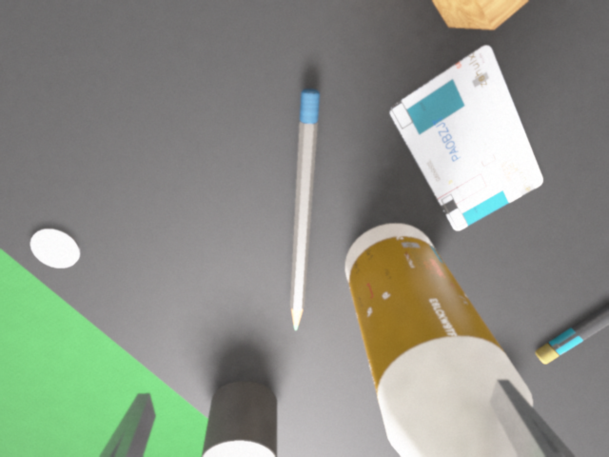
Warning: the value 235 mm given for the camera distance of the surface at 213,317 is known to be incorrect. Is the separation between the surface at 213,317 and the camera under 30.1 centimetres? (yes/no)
Yes.
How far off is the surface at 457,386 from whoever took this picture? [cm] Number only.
13.1
